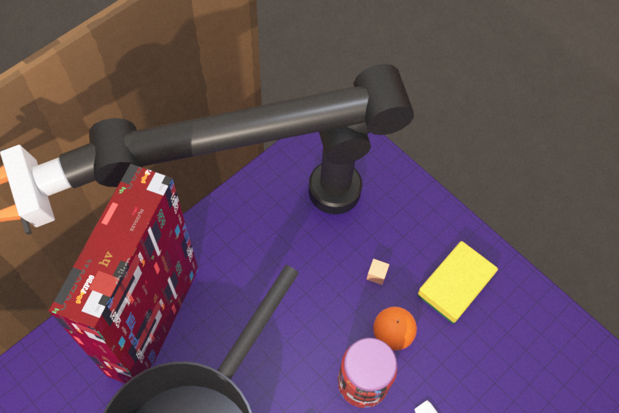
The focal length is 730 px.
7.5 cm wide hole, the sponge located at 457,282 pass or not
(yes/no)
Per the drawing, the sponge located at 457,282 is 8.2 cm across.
No
